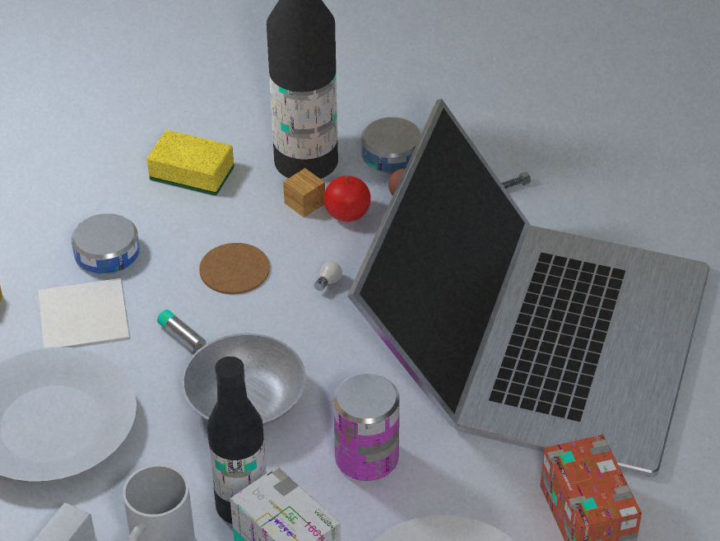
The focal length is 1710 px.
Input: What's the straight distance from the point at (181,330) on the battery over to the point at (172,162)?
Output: approximately 0.29 meters
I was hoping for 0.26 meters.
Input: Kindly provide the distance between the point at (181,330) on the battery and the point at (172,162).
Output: approximately 0.29 meters
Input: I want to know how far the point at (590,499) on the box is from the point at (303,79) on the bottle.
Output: approximately 0.69 meters
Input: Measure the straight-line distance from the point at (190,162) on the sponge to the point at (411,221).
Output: approximately 0.4 meters
